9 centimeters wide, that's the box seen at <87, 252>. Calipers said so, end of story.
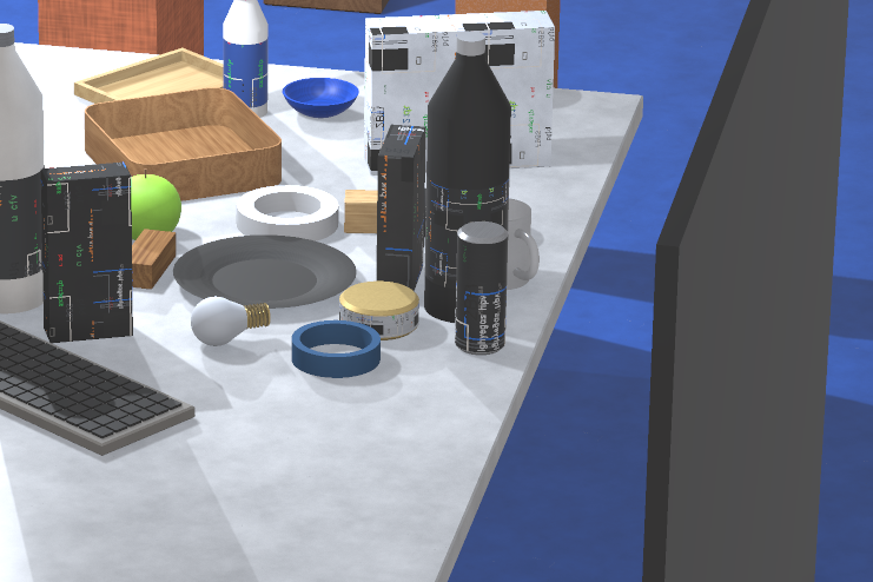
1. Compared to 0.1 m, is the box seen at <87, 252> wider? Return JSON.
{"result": false}
